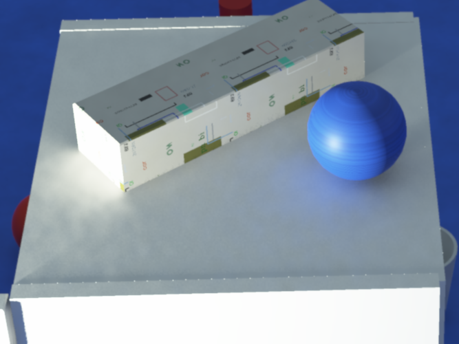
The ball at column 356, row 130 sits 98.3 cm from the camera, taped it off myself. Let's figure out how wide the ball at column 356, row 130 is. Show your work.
Distance = 98.3 cm (from the question)
Endpoints: (307, 130), (406, 130)
Size in pixels = 406 - 307 = 99 px
Focal length: about 1740 px
Real size = distance * size in pixels / focal length = 98.3 * 99 / 1740 = 5.6 cm
